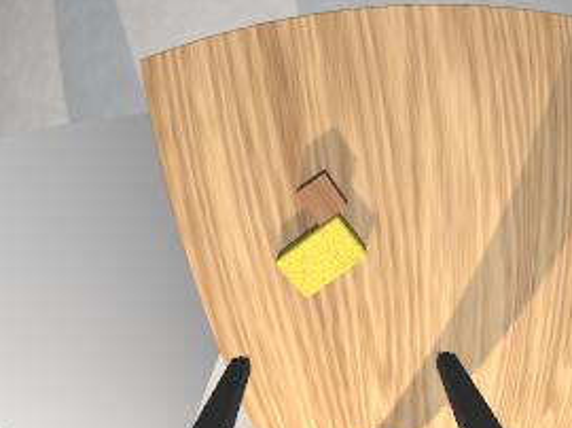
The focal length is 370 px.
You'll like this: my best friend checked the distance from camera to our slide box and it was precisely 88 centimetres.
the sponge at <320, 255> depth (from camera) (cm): 38
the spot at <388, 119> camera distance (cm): 35.9
